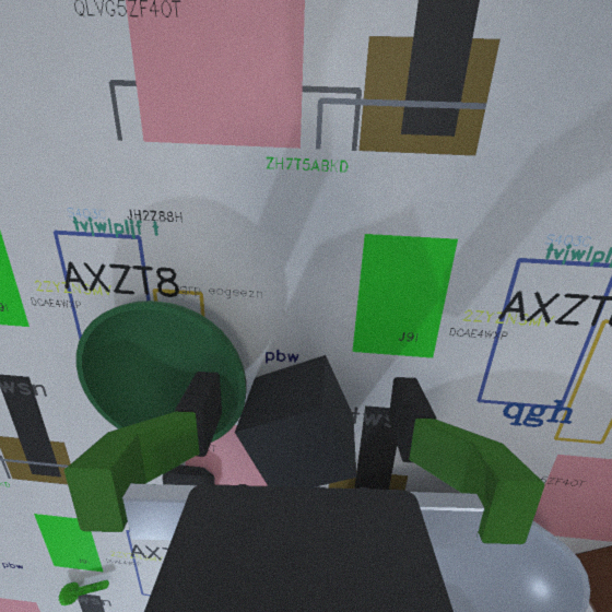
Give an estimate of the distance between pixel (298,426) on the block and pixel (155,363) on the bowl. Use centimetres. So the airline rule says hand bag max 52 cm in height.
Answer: About 8.9 cm
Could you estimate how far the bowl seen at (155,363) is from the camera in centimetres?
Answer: About 19.3 cm
